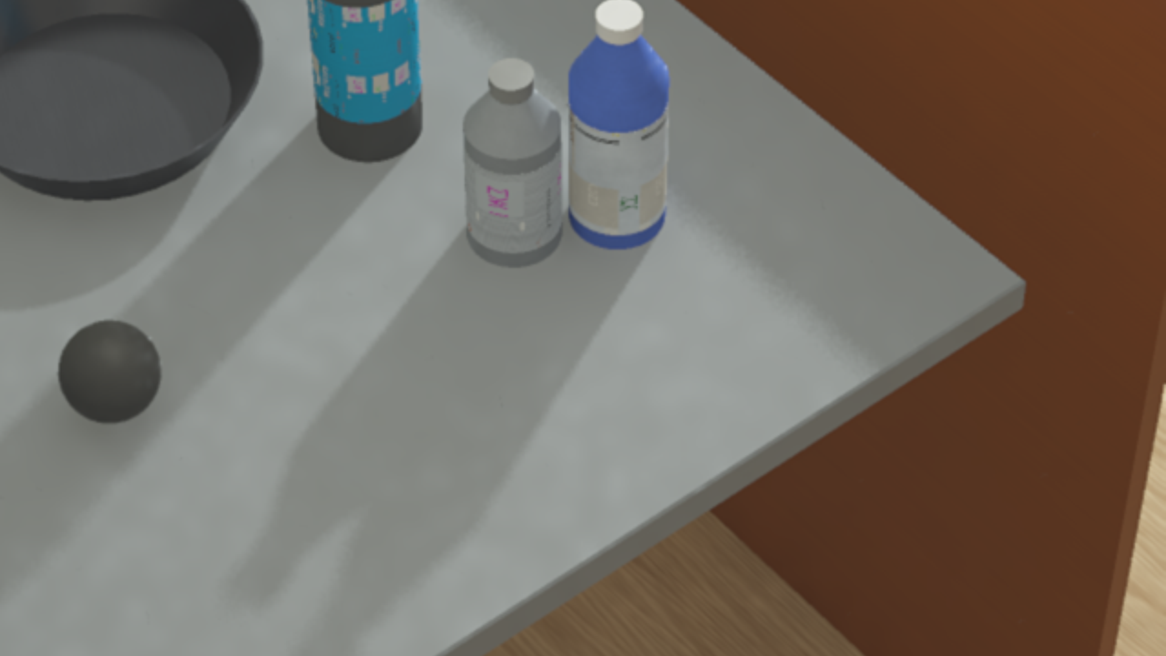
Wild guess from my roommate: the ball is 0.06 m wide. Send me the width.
0.07 m.

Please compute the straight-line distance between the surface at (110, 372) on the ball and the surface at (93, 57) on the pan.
0.36 m.

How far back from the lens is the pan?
2.5 m.

